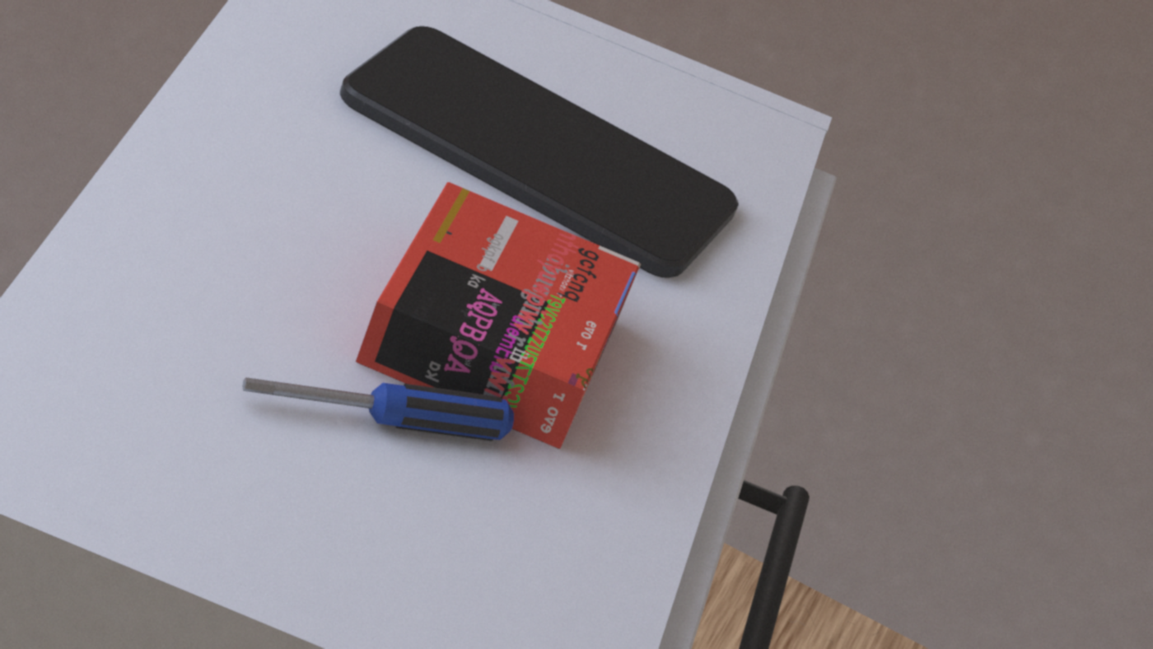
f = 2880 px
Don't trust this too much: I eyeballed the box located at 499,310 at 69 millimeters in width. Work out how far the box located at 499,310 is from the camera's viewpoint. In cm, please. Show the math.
True size ≈ 7.7 cm
Edge pixels: (396, 269), (600, 356)
Size in the image = √((600 - 396)² + (356 - 269)²) = 222 px
Depth = focal length · true size / size in the image = 2880 · 7.7 / 222 = 99.9 cm
